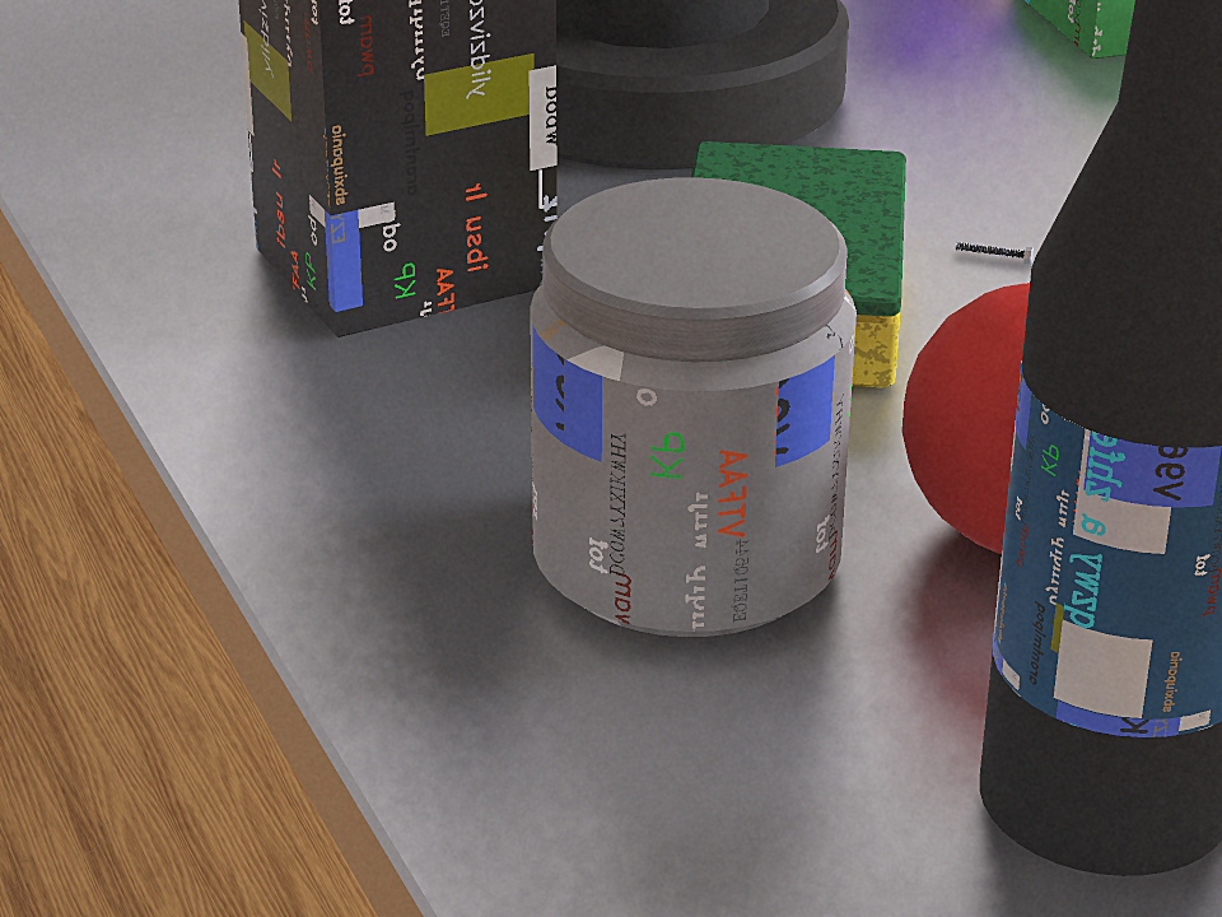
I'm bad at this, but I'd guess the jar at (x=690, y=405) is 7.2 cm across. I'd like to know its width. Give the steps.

Depth ≈ 66.6 cm
Edges: (531, 406), (849, 406)
Apparent span = 849 - 531 = 318 px
Focal length ≈ 2610 px
True span = depth × apparent span / focal length = 66.6 × 318 / 2610 = 8.1 cm
